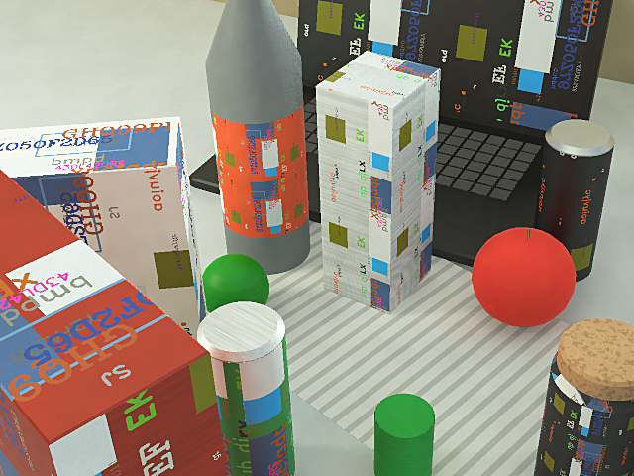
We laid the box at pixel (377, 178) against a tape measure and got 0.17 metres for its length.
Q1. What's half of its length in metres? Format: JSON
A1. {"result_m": 0.085}

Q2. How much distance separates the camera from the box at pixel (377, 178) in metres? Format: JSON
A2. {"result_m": 0.565}

